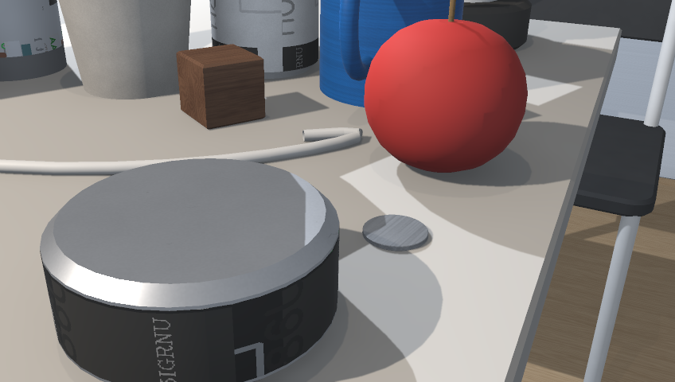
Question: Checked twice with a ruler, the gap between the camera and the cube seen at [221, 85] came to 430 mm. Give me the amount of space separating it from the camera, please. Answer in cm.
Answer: 43 centimeters

